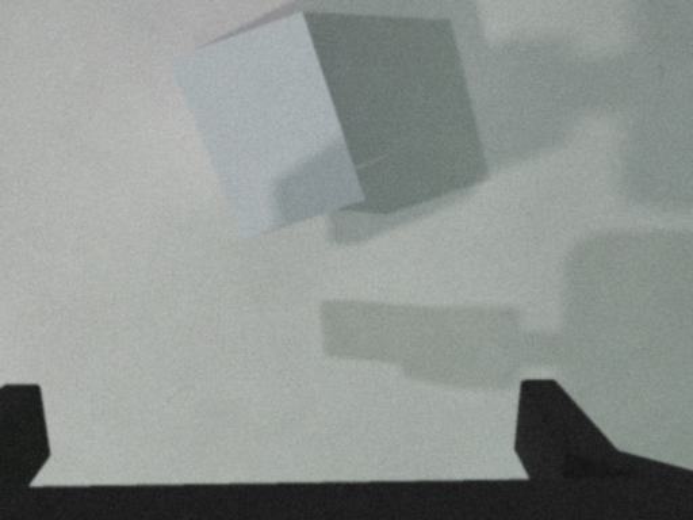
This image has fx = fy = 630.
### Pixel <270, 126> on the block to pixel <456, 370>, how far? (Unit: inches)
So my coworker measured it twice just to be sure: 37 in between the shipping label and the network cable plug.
3.8 in

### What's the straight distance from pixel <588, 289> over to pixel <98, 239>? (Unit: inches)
5.3 in

